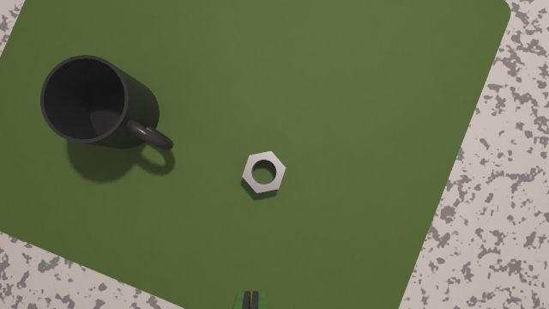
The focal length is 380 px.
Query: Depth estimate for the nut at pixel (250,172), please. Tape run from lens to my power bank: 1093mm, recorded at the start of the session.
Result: about 380mm
